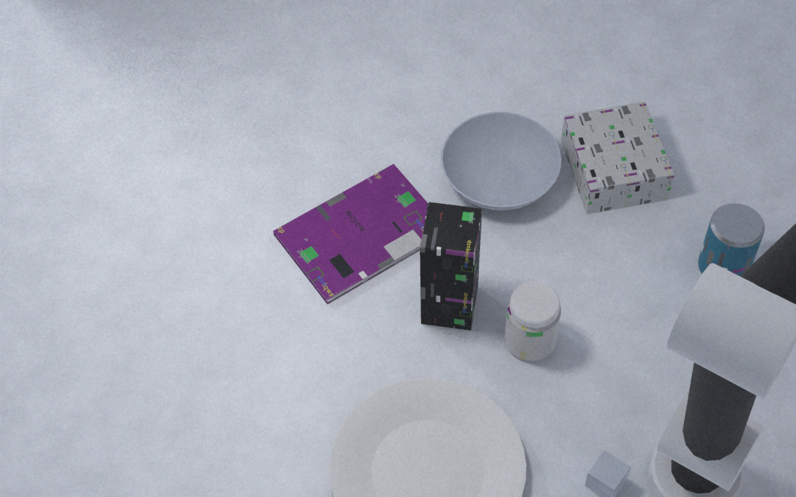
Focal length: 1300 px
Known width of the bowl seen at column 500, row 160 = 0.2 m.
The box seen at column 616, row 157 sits 2.2 m from the camera.
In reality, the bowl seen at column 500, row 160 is 0.2 m wide.
